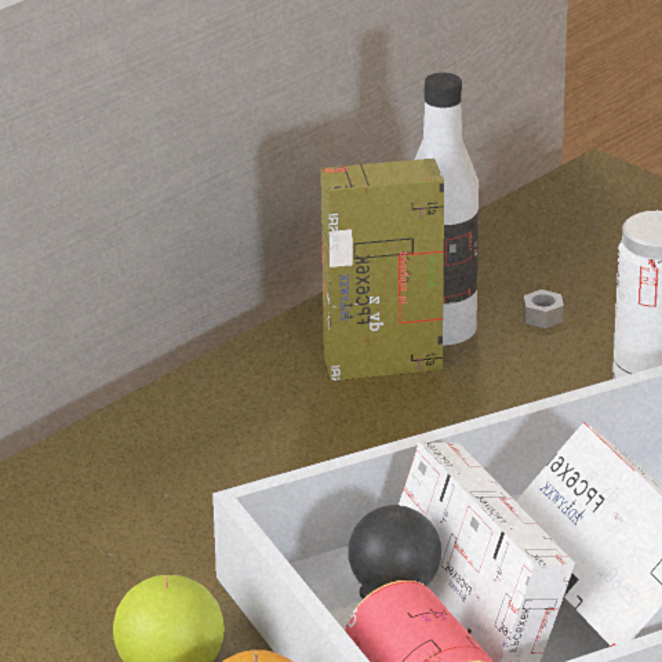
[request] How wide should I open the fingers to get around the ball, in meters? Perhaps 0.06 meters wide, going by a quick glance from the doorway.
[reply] 0.07 meters
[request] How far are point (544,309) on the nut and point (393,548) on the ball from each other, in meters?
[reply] 0.45 meters
